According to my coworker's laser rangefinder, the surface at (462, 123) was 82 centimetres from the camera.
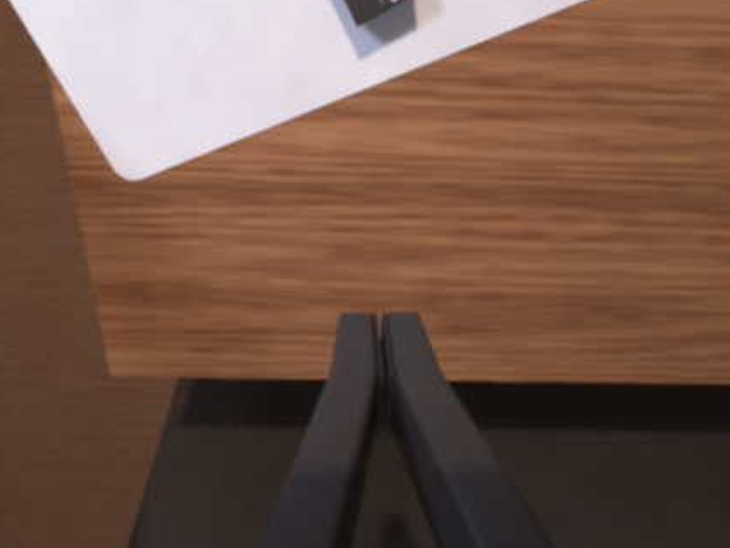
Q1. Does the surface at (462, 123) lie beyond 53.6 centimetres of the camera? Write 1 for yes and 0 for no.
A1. 1

